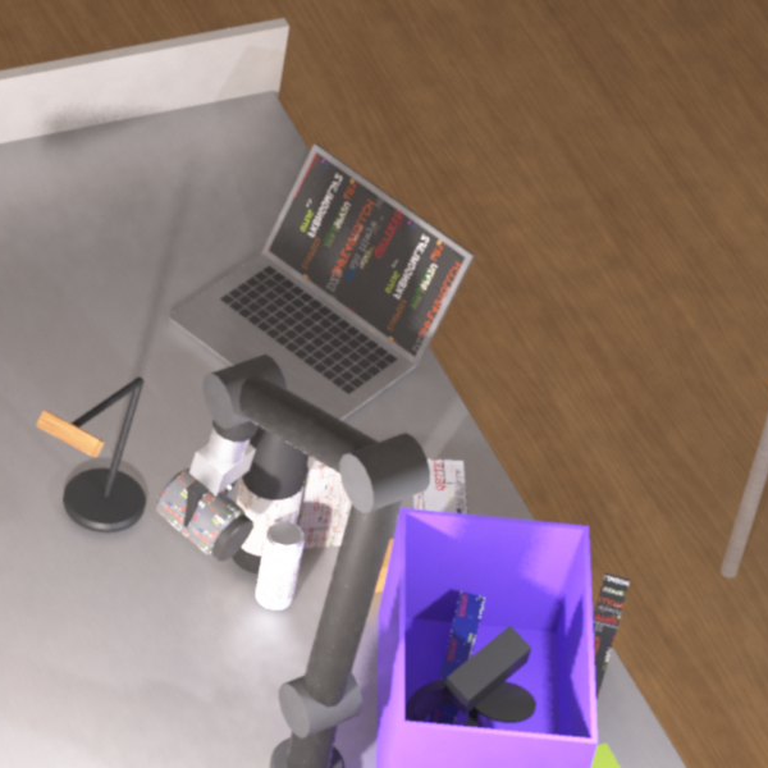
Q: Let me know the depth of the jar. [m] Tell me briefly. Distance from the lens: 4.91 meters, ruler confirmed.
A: That's 4.91 meters.
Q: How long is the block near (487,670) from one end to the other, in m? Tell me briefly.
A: 0.12 meters.
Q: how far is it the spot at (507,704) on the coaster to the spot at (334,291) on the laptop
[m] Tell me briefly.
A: It comes to 0.91 meters.
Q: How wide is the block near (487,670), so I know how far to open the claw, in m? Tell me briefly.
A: 0.05 meters wide.
